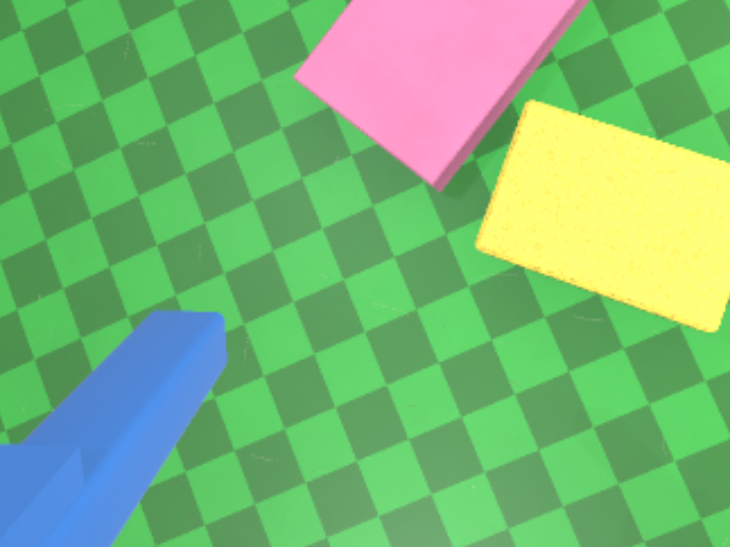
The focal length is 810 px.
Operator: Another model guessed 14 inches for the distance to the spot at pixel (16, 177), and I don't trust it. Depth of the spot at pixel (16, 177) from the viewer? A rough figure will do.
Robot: approx. 15 inches
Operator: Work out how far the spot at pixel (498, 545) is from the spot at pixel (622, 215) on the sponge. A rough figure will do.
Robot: approx. 6 inches
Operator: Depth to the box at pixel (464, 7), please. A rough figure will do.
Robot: approx. 13 inches
